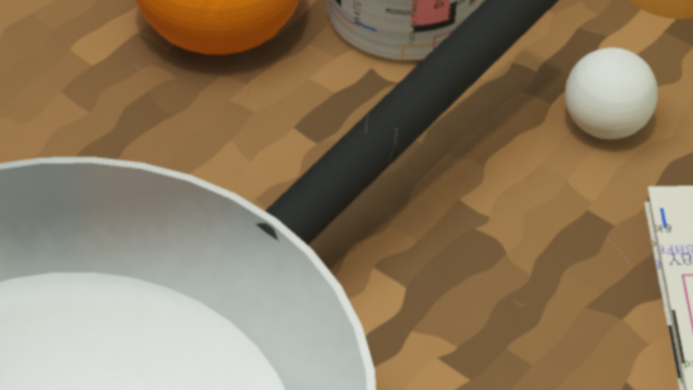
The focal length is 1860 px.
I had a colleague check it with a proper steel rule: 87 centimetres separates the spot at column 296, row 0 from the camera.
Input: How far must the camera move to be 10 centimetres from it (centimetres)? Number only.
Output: 77
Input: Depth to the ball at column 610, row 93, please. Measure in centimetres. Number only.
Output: 83.3
